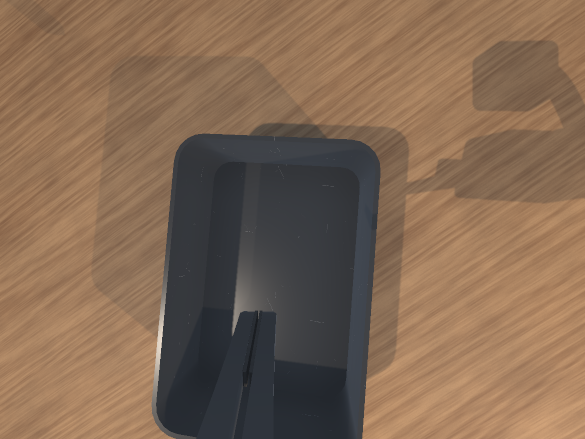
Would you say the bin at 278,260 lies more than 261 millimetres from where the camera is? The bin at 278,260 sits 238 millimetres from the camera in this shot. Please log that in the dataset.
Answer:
nope
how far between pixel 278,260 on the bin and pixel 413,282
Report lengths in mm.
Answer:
120 millimetres
